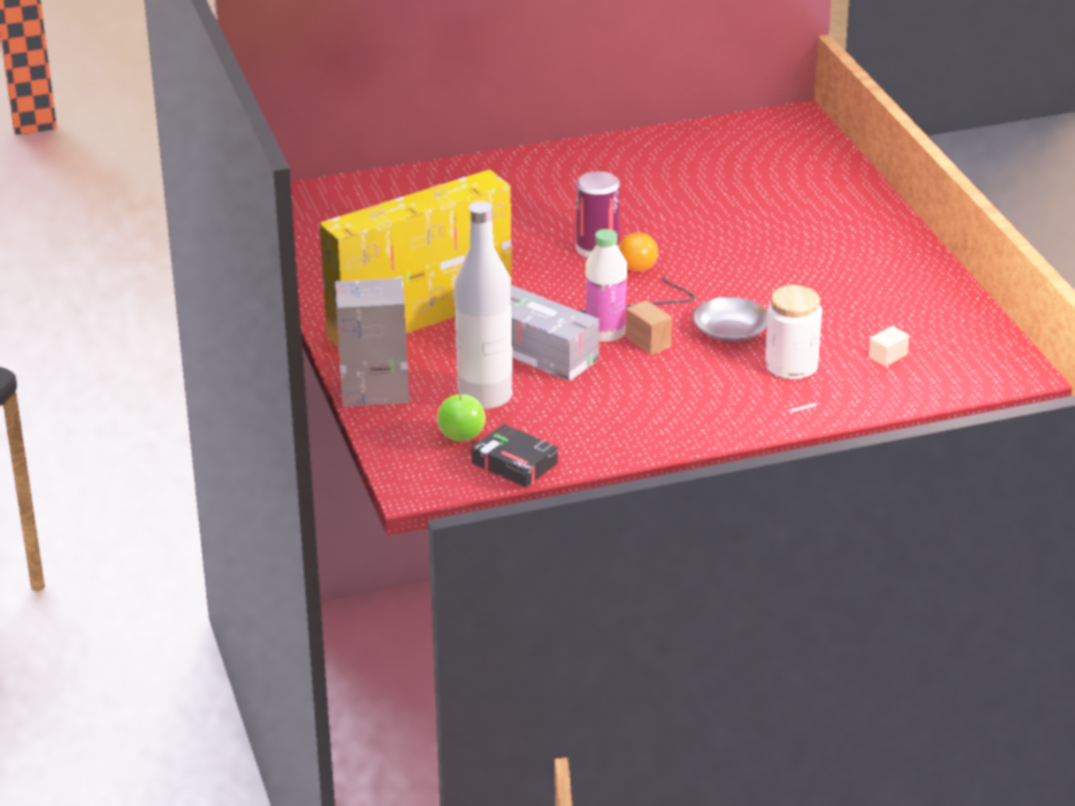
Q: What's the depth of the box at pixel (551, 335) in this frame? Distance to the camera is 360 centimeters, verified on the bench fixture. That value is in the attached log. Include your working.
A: Distance from the camera = 360.0 cm, as given
There's nothing to calculate: the depth is 360.0 cm.
